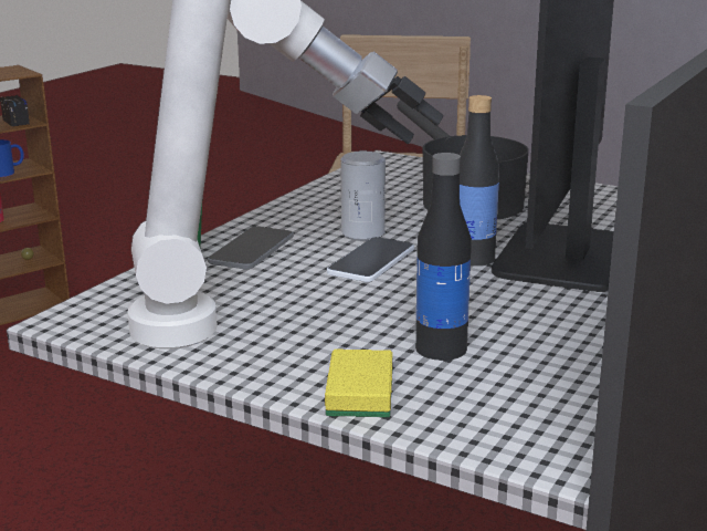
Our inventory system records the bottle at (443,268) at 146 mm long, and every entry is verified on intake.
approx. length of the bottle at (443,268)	146 mm
